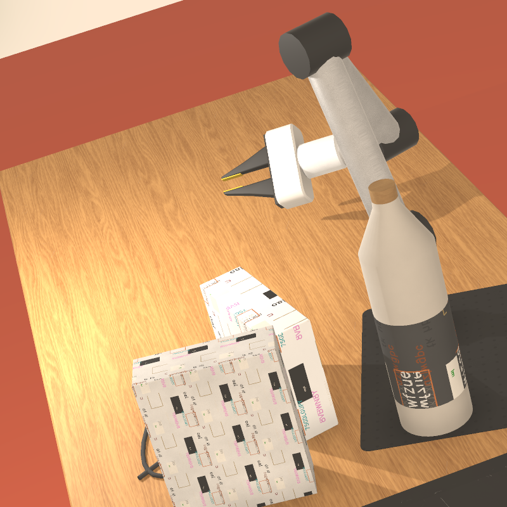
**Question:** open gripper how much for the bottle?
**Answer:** about 0.09 meters

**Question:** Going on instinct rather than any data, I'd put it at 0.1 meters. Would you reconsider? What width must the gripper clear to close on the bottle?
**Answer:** about 0.09 meters

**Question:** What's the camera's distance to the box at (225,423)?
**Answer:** about 1.66 meters

